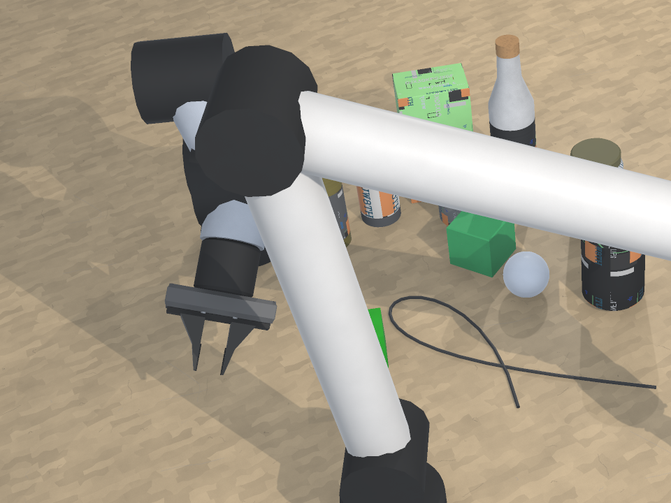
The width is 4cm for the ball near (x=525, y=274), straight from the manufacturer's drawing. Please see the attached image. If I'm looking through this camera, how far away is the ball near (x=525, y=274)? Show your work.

Actual size = 4.0 cm (given)
Edge pixels: (503, 274), (549, 274)
Size in the image = 549 - 503 = 46 px
Focal length ≈ 1240 px
Depth = focal length × actual size / size in the image = 1240 × 4.0 / 46 = 107.8 cm
